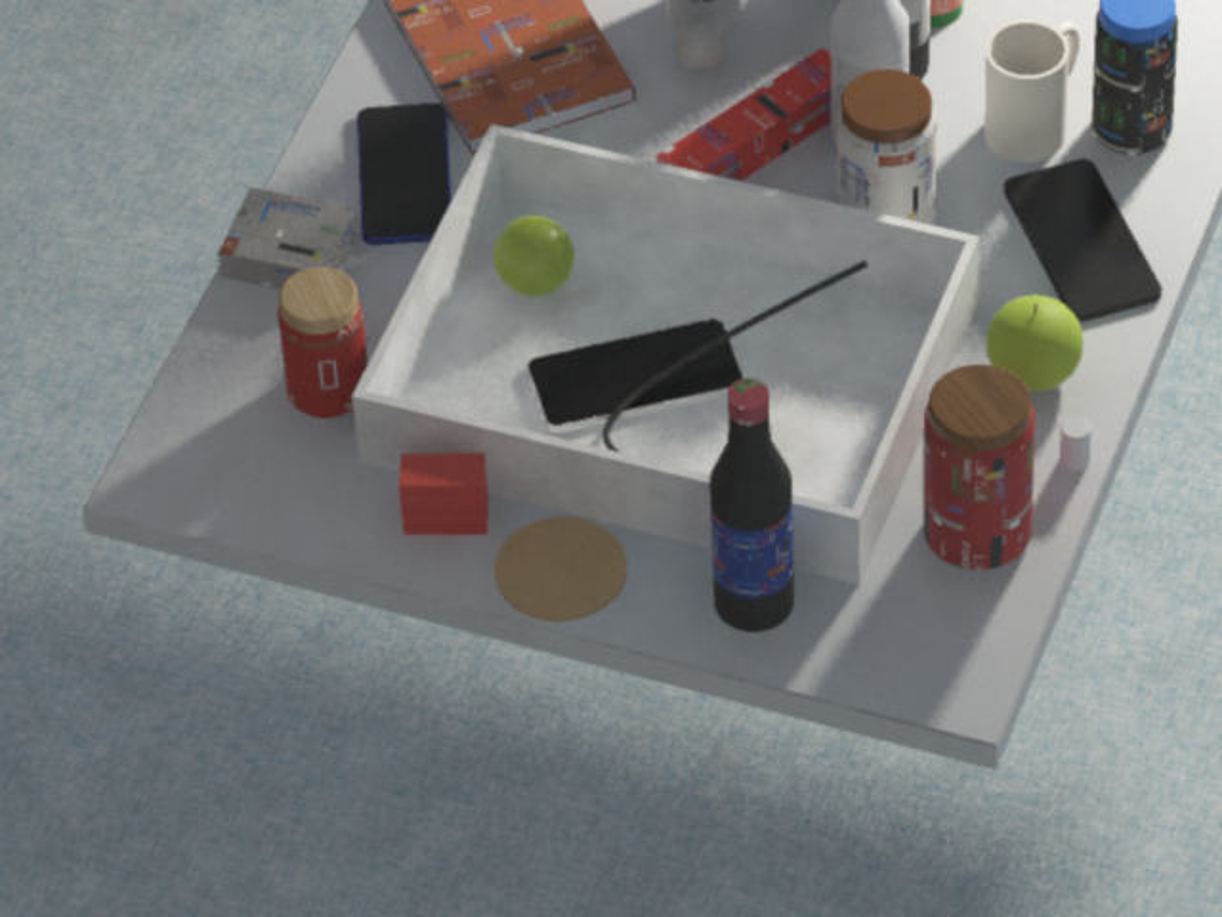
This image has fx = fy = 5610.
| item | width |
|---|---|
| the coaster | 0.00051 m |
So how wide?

Roughly 0.1 m. The 0.00051 m figure must have the wrong number or unit.

